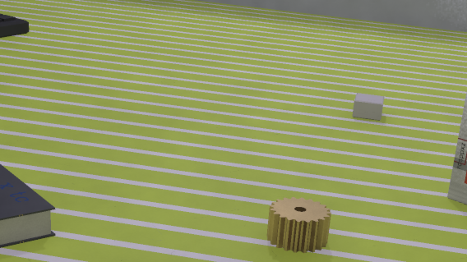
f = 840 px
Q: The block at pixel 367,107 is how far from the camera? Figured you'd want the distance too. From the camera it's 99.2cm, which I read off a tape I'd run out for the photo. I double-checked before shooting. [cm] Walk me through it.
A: Depth ≈ 99.2 cm (given)
Answer: 99.2 cm
